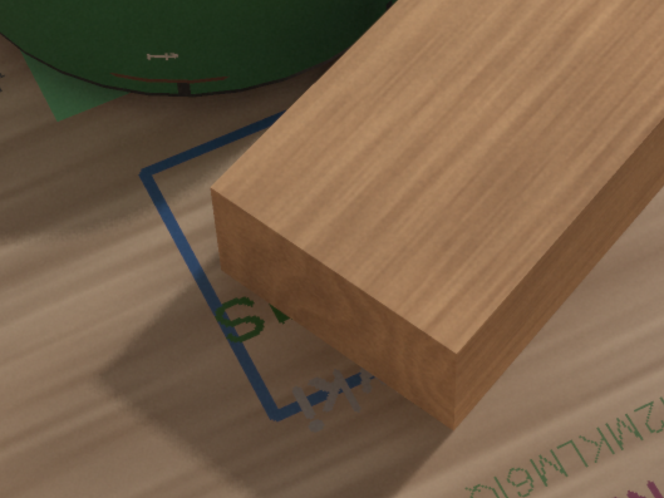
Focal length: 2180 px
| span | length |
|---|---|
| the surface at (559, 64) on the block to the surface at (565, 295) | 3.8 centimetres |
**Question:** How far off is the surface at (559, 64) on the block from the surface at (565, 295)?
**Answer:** 3.8 centimetres

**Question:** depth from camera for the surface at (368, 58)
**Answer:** 35.6 centimetres

